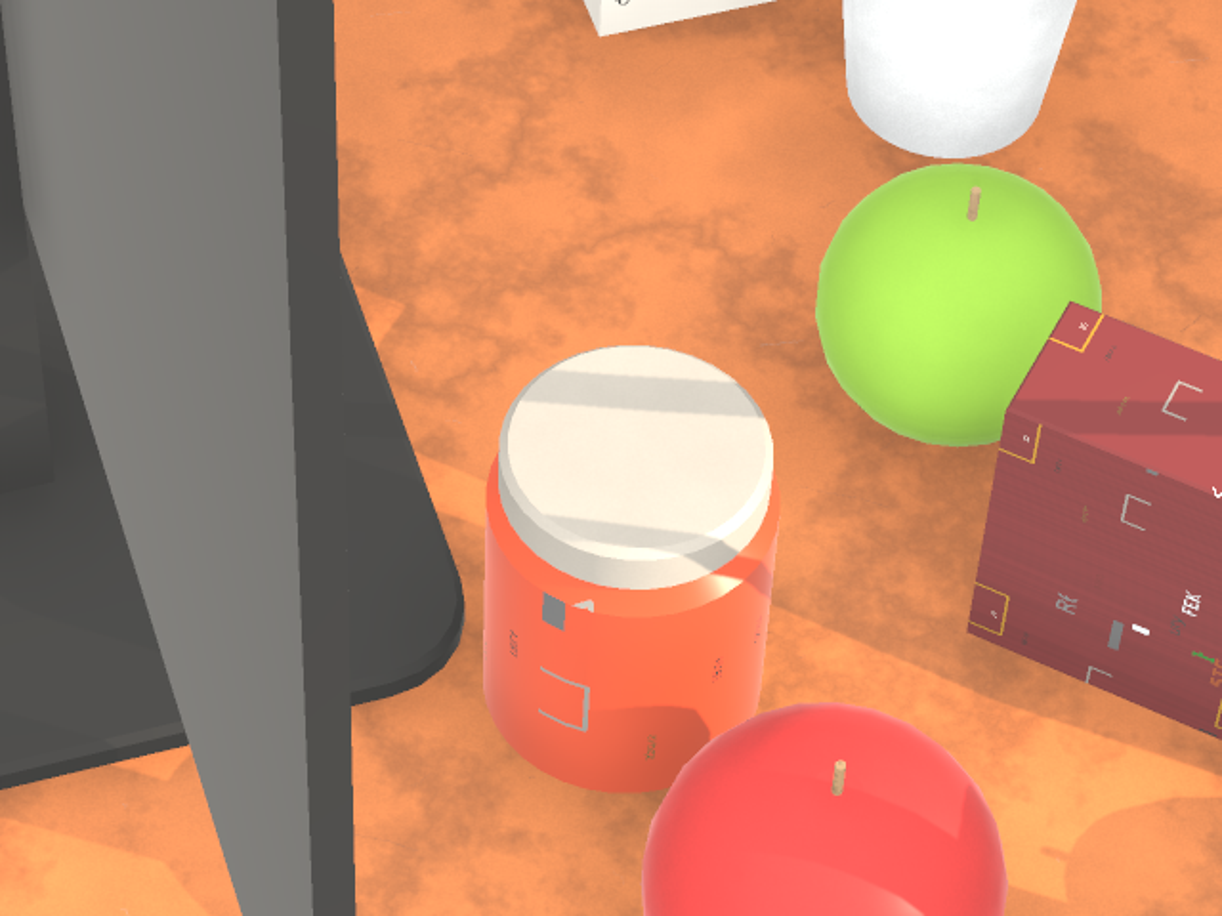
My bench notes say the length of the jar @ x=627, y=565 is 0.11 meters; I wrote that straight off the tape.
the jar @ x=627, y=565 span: 0.11 meters.
